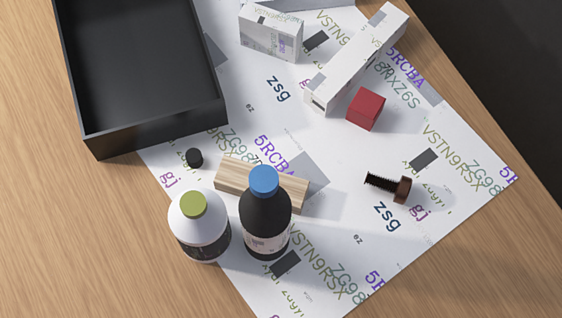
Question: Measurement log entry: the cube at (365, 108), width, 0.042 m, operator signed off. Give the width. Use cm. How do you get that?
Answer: Physical size = 4.2 cm (your figure)
No estimate is needed, so the answer is 4.2 cm.
